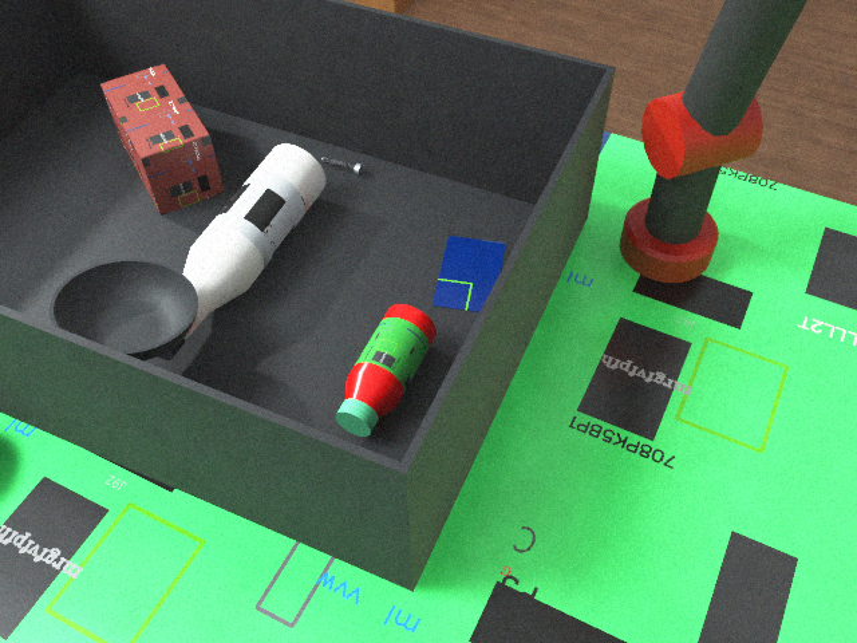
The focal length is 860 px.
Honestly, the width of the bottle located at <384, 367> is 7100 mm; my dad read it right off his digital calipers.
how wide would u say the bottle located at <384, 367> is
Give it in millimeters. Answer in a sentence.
I think there's been a mix-up: it looks like 43 mm, not 7100 mm.
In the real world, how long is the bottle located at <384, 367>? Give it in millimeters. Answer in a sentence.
It's about 112 mm long.
